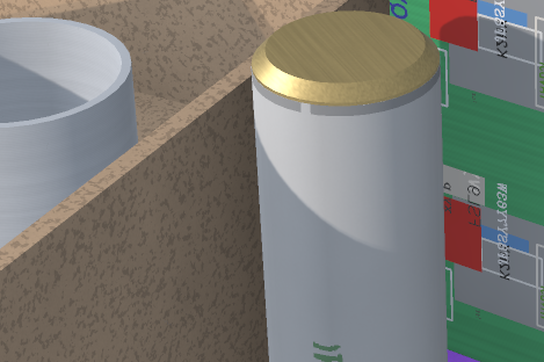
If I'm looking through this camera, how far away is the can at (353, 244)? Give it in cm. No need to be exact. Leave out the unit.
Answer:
78
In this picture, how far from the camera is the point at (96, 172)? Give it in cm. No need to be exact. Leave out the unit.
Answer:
86
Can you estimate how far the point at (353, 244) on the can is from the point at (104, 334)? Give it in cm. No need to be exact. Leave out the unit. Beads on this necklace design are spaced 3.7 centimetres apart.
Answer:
8
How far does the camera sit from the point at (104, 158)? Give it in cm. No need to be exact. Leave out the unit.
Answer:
86
